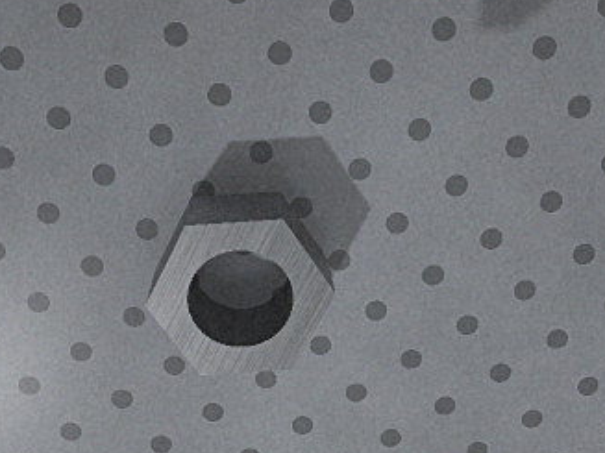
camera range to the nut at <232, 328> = 8.2 inches.
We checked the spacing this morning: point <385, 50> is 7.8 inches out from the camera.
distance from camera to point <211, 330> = 8 inches.
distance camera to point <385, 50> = 7.8 inches.
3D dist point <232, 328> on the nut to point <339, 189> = 1.7 inches.
